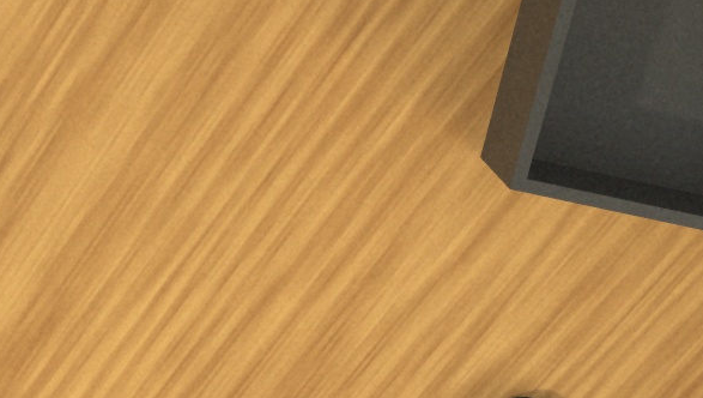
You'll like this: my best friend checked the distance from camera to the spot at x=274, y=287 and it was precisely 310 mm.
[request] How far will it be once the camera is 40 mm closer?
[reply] 270 mm
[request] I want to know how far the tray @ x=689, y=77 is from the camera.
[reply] 286 mm
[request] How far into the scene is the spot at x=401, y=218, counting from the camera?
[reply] 303 mm
